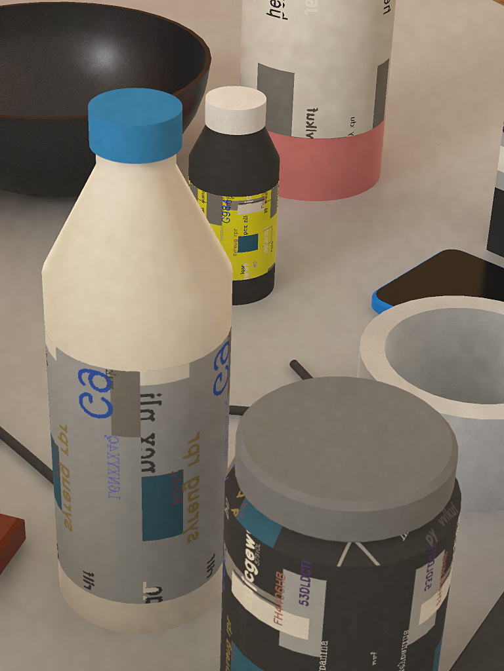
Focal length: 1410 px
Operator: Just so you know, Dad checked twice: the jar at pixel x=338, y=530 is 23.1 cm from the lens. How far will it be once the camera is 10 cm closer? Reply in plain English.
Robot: Going by the figure you gave, it's 13.1 cm.
